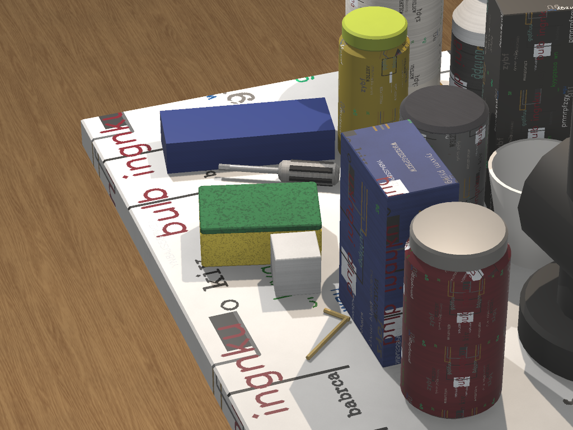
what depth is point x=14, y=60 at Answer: The camera is 332 cm from point x=14, y=60.
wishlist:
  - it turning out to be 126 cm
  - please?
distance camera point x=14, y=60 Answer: Approximately 332 cm.
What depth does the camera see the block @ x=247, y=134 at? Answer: Approximately 187 cm.
